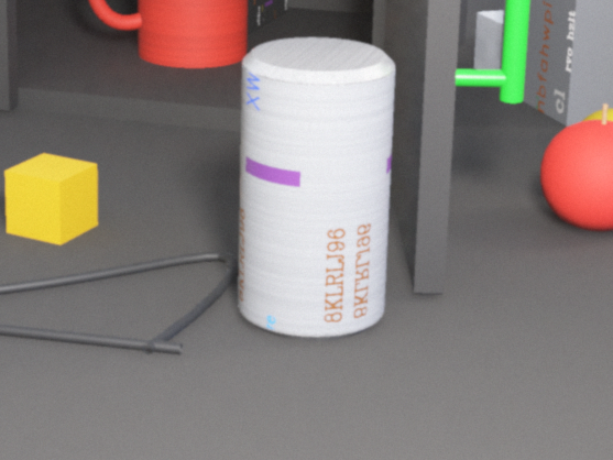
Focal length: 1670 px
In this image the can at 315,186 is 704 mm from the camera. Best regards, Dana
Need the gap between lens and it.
704 mm.
